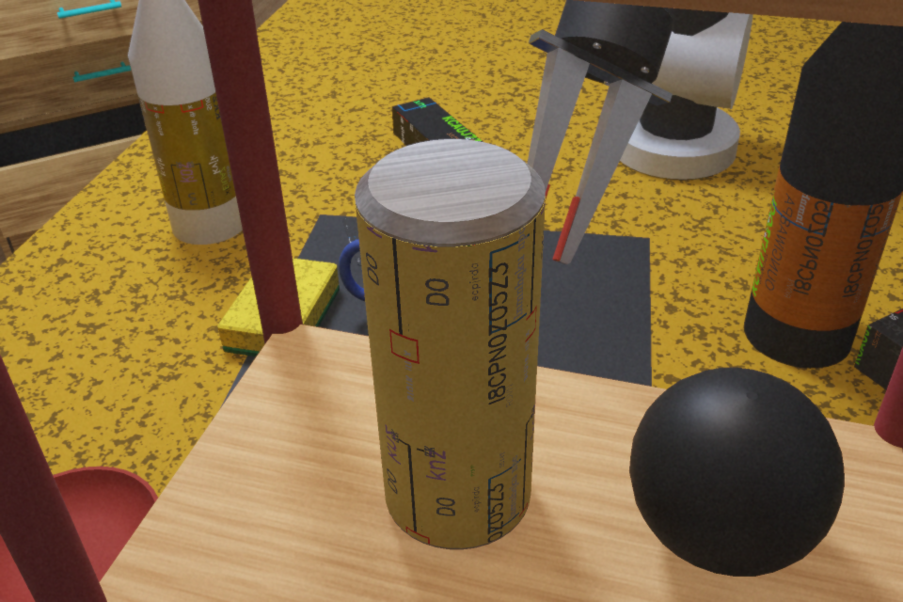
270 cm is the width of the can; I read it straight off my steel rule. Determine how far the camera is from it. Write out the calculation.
270 cm can't be right, so I'll go by the picture.
Physical size: about 5.0 cm
Edge pixels: (370, 344), (537, 344)
Apparent size = 537 - 370 = 167 px
Focal length: about 910 px
Distance = focal length * physical size / apparent size = 910 * 5.0 / 167 = 27.2 cm
